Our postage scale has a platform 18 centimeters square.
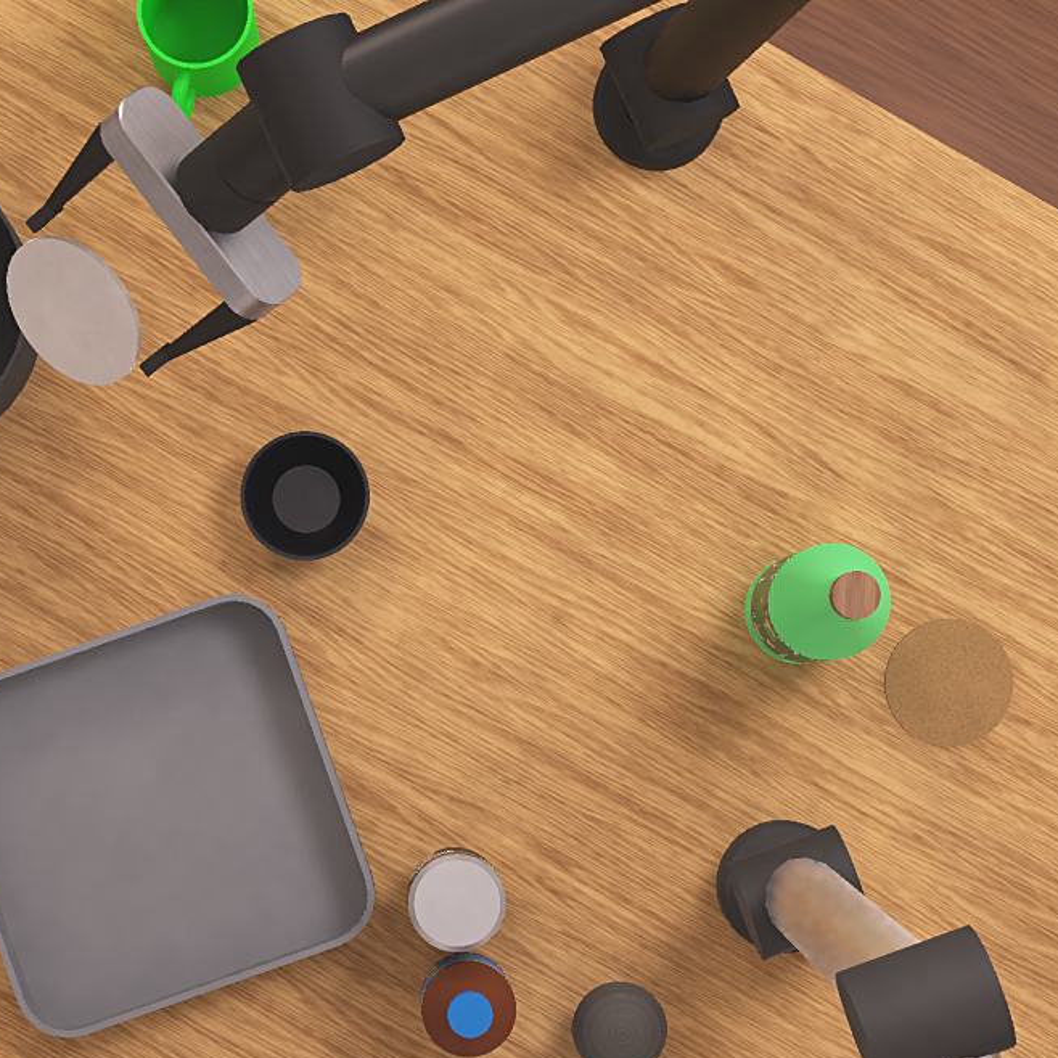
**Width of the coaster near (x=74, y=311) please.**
10 centimeters.

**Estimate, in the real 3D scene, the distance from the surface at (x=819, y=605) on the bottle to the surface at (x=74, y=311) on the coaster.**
50 centimeters.

